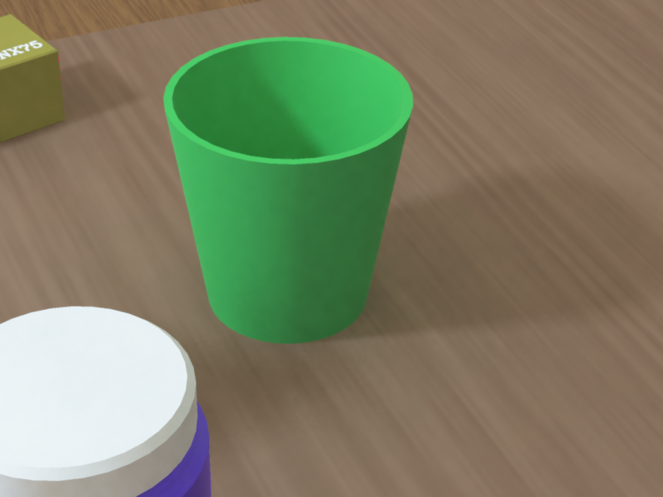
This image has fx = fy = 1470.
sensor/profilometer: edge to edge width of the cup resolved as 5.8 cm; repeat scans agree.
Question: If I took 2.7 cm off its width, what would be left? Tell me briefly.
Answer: Going by the figure you gave, it's 3.1 cm.

